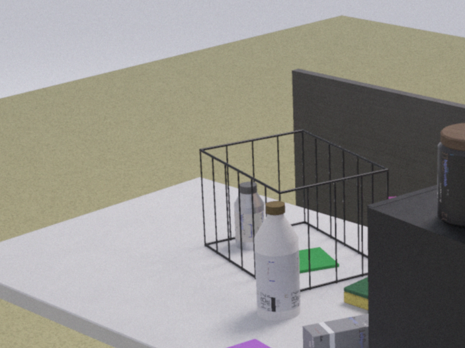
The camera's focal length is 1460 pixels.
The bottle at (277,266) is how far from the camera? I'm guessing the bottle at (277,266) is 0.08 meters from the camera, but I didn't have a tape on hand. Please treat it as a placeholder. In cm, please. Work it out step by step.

Real span ≈ 6.5 cm
Opposite edges: (255, 261), (298, 260)
Span in the image = √((298 − 255)² + (261 − 260)²) = 43 px
Depth = focal length × real span ÷ span in the image = 1460 × 6.5 ÷ 43 = 220.7 cm
